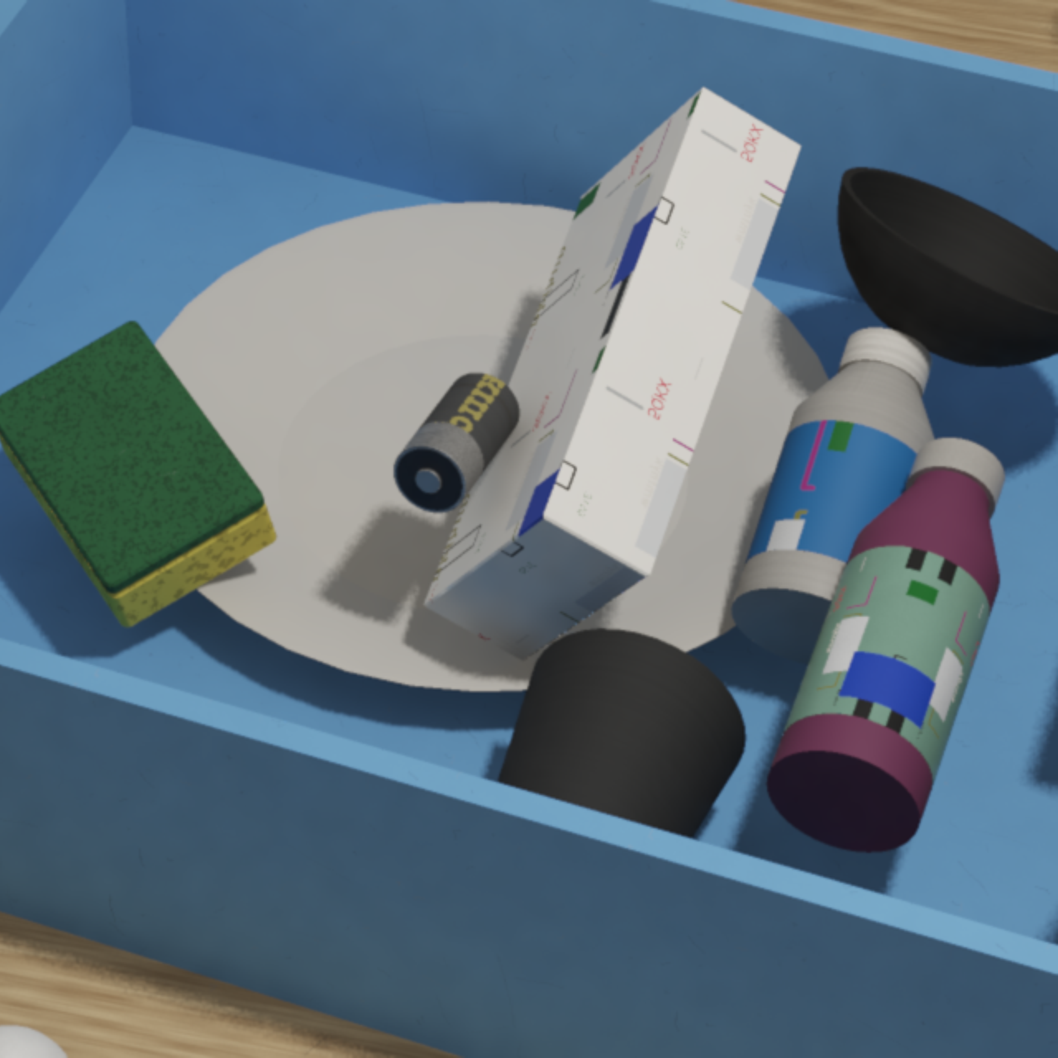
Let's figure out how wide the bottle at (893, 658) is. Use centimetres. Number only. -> 4.7
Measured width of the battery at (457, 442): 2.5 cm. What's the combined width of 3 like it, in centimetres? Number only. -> 7.5
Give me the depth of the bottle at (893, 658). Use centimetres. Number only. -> 111.9
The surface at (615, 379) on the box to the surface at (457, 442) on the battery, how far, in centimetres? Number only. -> 5.6
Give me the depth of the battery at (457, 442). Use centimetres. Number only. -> 118.7
